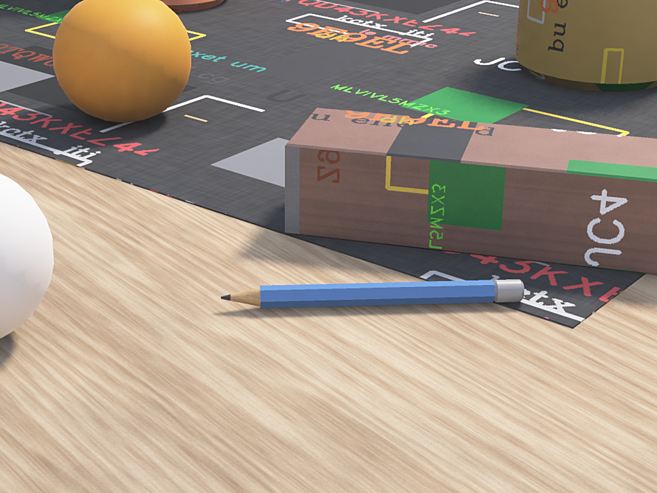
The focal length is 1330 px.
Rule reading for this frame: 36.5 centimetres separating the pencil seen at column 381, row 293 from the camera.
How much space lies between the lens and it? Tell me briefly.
From what you told me, 36.5 centimetres.

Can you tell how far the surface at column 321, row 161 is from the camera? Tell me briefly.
40 centimetres from the camera.

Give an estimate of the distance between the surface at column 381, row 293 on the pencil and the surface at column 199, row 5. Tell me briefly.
33.9 centimetres

